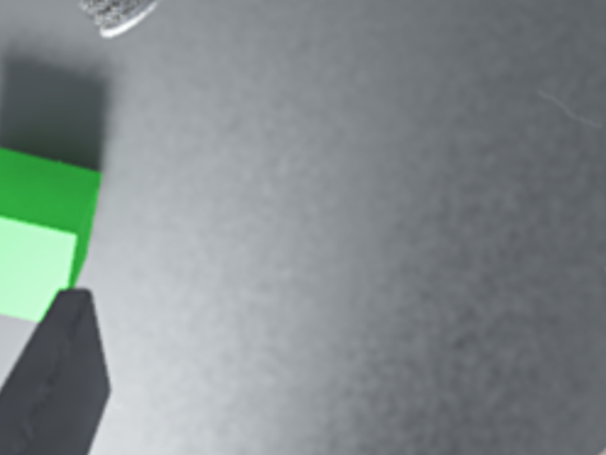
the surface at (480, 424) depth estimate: 12.1 inches
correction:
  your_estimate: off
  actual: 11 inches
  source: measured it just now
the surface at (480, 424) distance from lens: 11 inches
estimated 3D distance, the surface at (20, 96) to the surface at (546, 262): 5.1 inches
